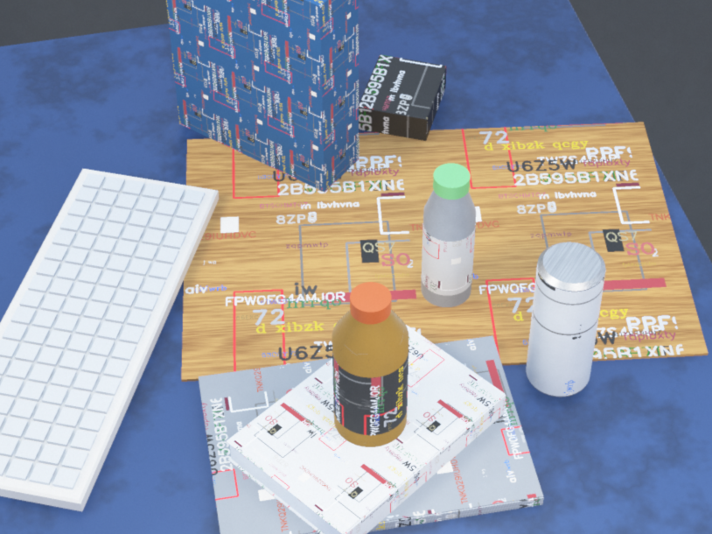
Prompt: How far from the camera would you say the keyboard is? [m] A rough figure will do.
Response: 1.34

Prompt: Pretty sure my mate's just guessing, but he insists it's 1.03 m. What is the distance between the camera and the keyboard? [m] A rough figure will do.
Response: 1.34

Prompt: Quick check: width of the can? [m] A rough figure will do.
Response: 0.05

